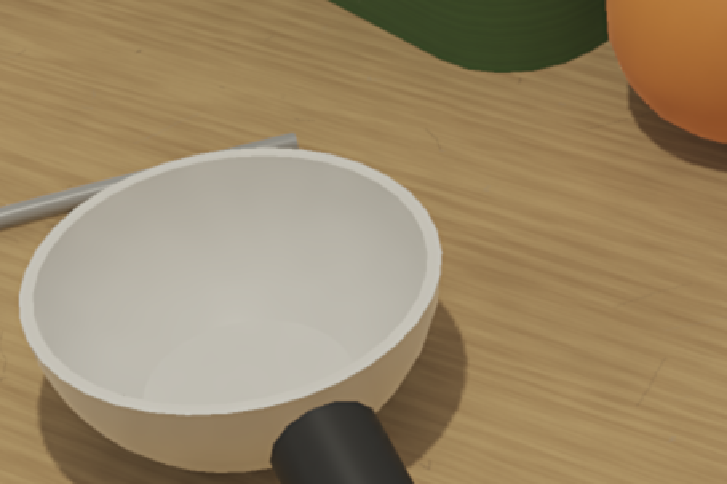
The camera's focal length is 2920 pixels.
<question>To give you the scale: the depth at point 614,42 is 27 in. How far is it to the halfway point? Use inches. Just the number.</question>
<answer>13.5</answer>
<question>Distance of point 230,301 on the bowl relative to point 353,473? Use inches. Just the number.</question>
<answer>6</answer>
